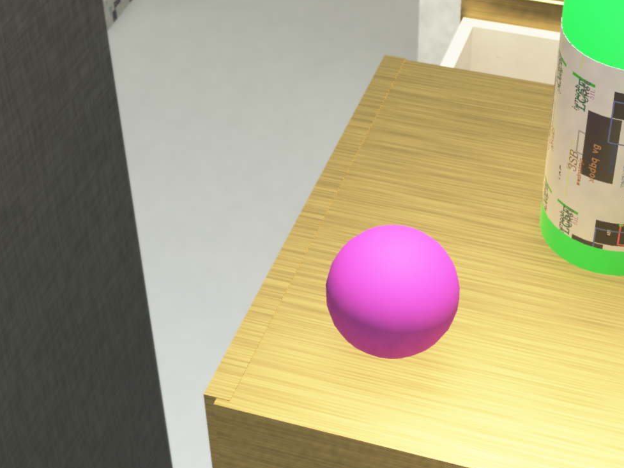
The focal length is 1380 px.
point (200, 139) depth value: 276.7 cm.
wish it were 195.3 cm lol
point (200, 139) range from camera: 276.7 cm.
